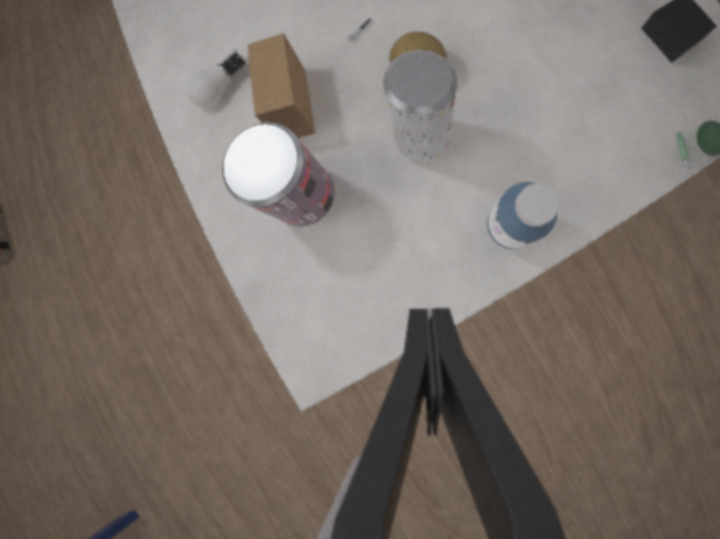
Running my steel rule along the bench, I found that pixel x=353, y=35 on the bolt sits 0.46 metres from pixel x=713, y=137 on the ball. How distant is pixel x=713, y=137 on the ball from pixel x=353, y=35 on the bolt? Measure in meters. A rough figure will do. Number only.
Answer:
0.46
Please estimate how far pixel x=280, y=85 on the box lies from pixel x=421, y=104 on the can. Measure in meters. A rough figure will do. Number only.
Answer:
0.17
